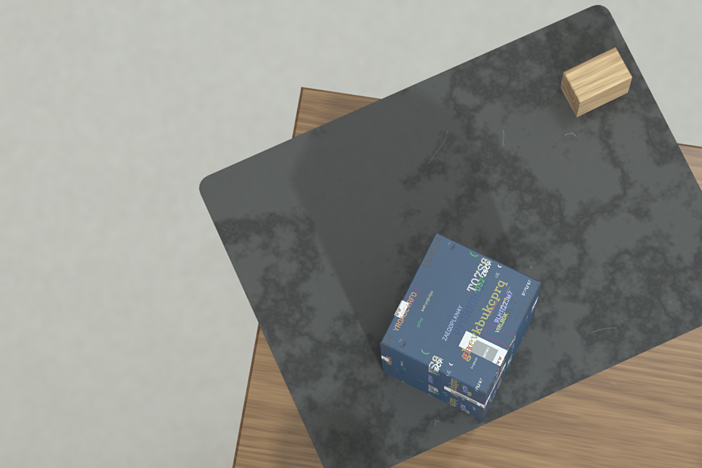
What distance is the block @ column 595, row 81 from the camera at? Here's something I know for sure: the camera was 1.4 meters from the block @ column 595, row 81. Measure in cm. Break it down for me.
Distance from the camera = 140.0 cm (given)
There's nothing to calculate: the depth is 140.0 cm.
